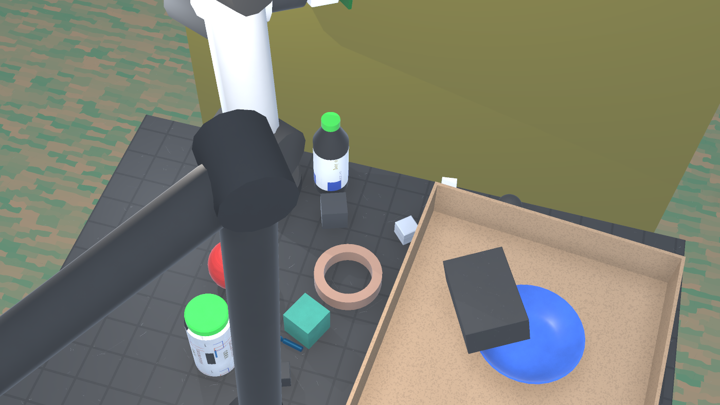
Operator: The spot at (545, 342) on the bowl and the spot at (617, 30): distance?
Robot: 0.52 m
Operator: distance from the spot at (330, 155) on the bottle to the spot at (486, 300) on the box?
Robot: 0.34 m
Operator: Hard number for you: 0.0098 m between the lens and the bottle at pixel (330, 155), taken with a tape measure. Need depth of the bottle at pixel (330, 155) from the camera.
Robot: That 0.0098 m doesn't fit this picture. I'd estimate 1.45 m.
